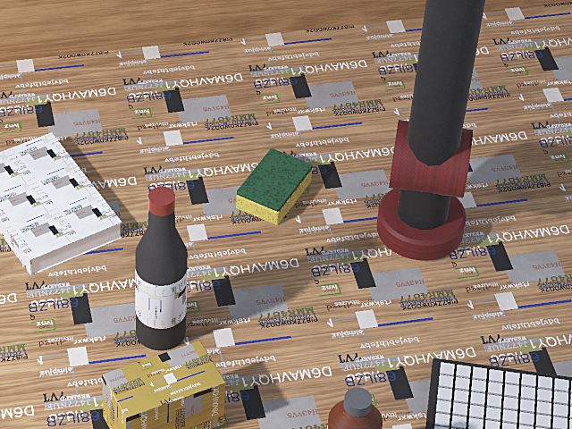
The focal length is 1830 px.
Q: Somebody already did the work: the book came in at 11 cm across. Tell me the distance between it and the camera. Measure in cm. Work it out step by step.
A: Actual span ~ 11.0 cm (your figure)
Endpoints: (0, 232), (83, 173)
Span in pixels = sqrt((83 - 0)**2 + (232 - 173)**2) = 102 px
Depth = focal length * actual span / span in pixels = 1830 * 11.0 / 102 = 197.4 cm
